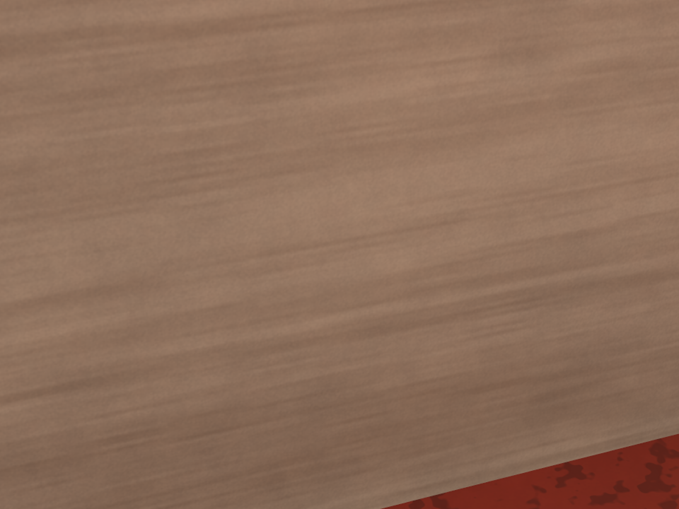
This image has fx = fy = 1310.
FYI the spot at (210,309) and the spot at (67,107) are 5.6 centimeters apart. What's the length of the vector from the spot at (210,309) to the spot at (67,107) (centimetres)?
5.6 centimeters

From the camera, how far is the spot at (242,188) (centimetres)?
26.5 centimeters

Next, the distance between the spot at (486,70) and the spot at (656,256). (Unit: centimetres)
7.5 centimeters

